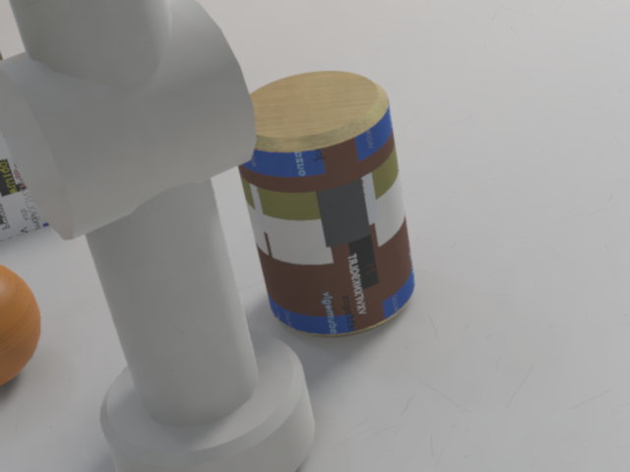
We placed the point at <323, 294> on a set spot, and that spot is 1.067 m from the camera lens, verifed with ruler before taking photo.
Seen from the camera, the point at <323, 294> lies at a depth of 1.067 m.
